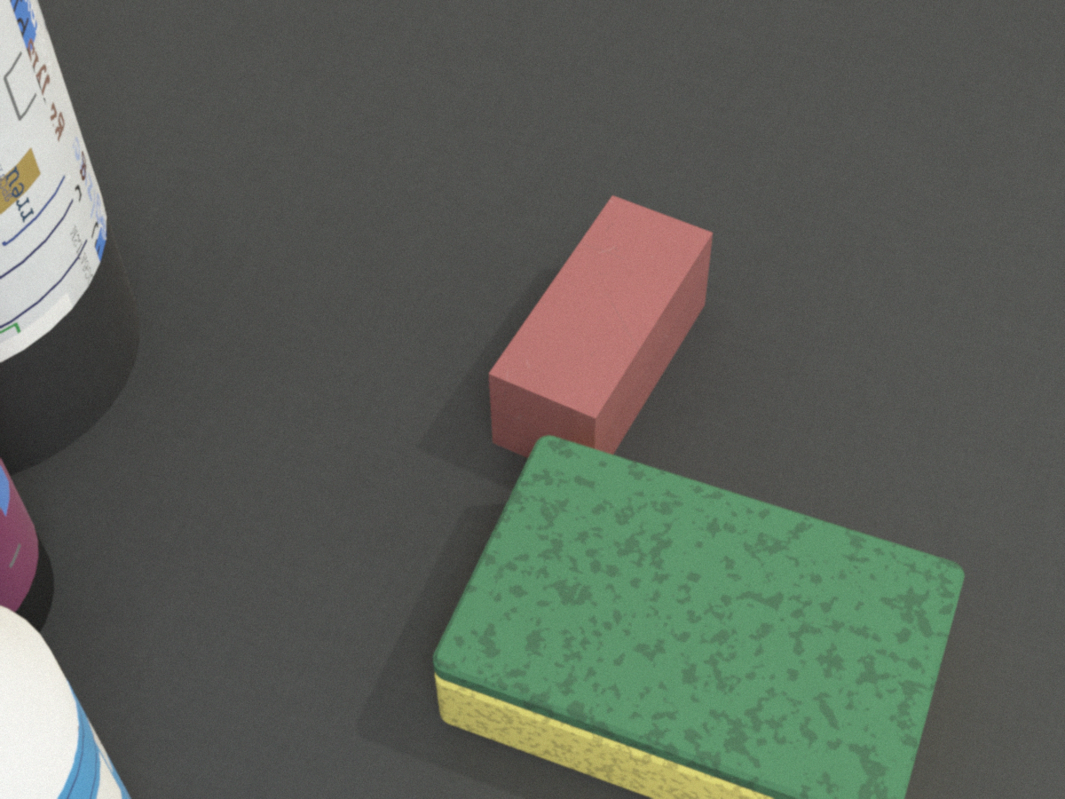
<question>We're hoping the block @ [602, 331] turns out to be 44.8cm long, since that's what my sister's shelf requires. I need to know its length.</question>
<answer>7.2cm</answer>
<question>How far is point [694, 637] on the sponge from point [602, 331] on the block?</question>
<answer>8.5cm</answer>
